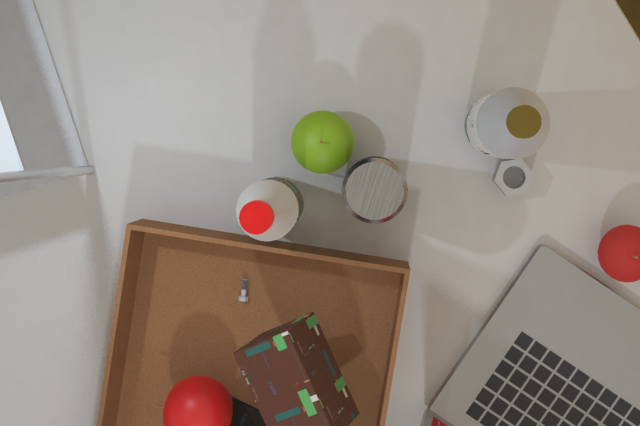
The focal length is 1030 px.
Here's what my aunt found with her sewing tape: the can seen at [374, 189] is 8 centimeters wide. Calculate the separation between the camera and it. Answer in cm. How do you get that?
Real size = 8.0 cm (given)
Edge pixels: (351, 213), (397, 167)
Size in pixels = sqrt((397 - 351)^2 + (213 - 167)^2) = 65 px
Depth = focal length * real size / size in pixels = 1030 * 8.0 / 65 = 126.8 cm
